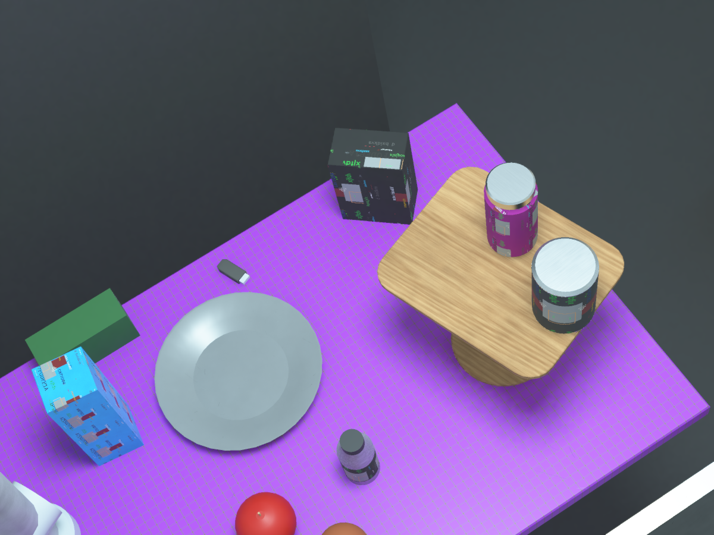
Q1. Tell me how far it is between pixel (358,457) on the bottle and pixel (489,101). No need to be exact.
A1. About 151 cm

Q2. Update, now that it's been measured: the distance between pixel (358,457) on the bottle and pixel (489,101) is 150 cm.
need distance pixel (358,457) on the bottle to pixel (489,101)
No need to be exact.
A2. 150 cm

